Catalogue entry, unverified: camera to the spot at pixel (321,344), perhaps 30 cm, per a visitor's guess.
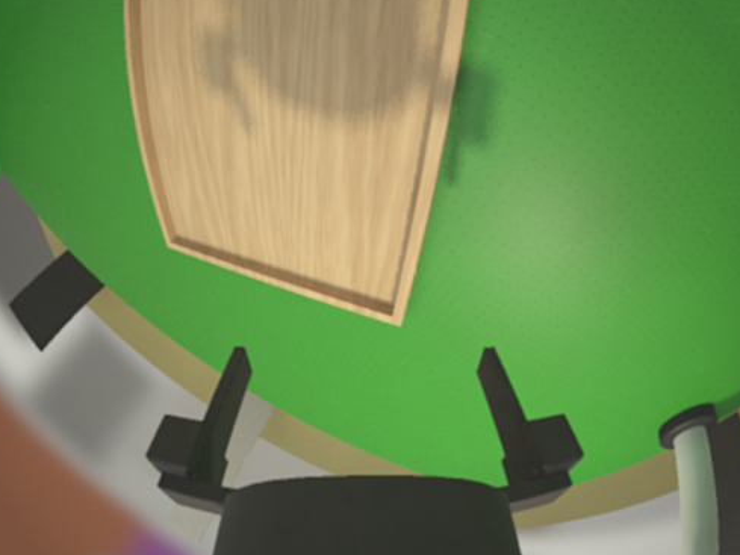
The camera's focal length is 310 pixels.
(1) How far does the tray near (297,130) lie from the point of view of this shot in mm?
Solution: Roughly 181 mm from the viewpoint.
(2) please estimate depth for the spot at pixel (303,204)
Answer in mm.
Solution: That's 217 mm.
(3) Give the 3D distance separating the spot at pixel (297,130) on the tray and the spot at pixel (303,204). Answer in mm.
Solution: Just about 55 mm.
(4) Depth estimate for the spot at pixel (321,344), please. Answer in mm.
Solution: About 326 mm from the camera.
